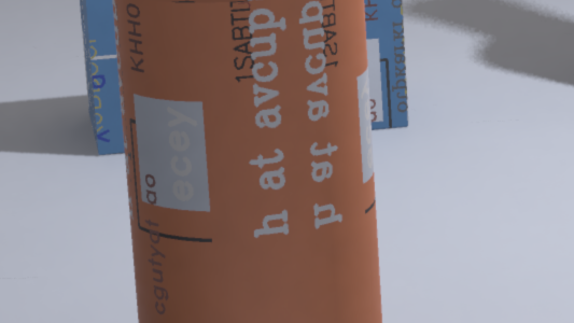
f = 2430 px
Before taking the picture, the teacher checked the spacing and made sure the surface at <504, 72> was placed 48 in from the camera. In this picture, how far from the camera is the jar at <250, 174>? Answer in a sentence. The z-distance from the camera to the jar at <250, 174> is 26.2 in.
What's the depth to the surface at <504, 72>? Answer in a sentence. The distance between the lens and the surface at <504, 72> is 48 in.
